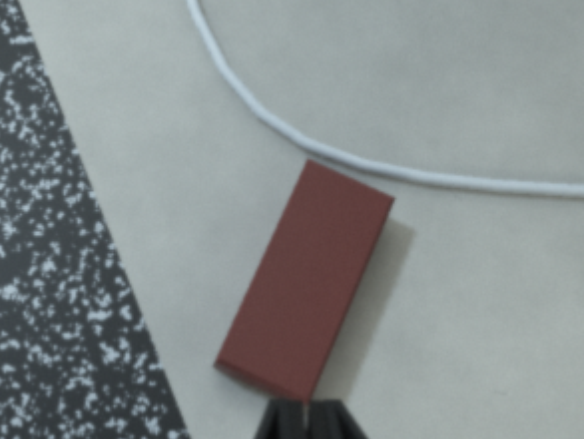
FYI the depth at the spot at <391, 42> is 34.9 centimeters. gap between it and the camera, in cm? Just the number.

34.9

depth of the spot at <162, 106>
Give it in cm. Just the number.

32.2

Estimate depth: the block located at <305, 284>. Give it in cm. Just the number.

28.5

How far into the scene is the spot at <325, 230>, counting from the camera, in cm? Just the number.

29.3

